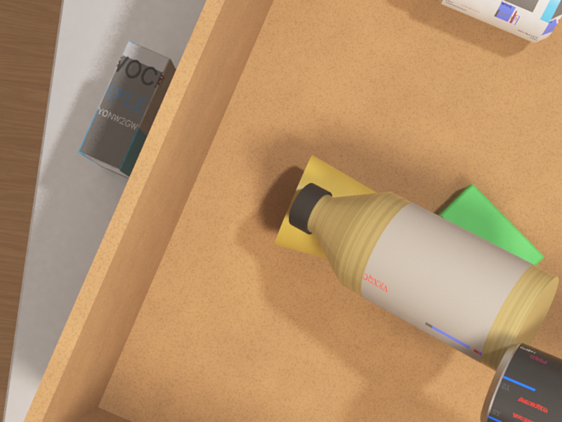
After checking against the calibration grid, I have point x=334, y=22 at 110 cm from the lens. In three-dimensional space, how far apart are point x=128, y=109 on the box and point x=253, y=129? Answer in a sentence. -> Going straight from point x=128, y=109 on the box to point x=253, y=129 covers 16.2 cm.
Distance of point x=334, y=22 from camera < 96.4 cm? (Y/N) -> N
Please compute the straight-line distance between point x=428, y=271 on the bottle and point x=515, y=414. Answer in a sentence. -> The straight-line distance between point x=428, y=271 on the bottle and point x=515, y=414 is 13.4 cm.
